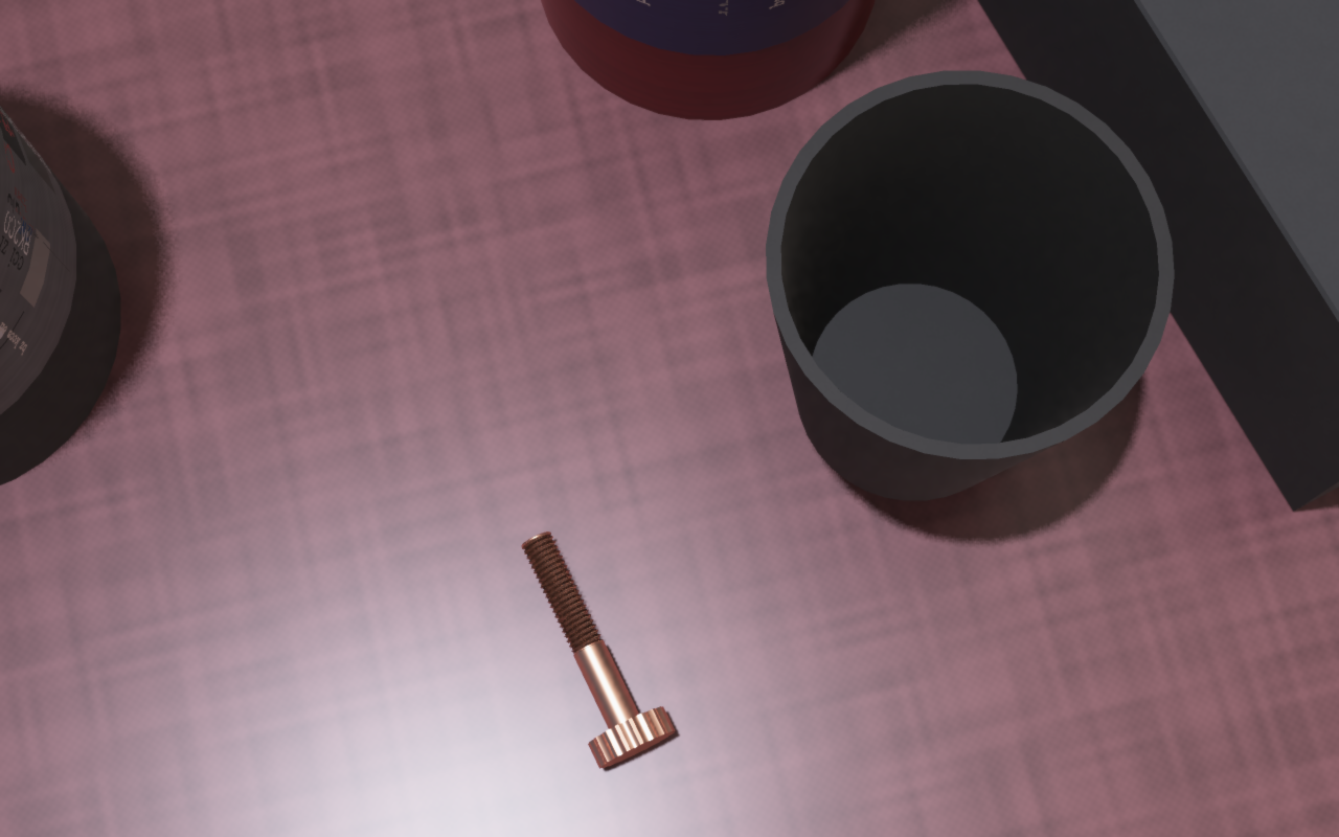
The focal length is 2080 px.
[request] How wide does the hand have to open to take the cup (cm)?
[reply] around 8.1 cm
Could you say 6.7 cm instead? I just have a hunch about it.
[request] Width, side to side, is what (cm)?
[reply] around 8.1 cm
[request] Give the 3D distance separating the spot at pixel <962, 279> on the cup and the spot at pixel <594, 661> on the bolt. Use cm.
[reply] around 12.6 cm
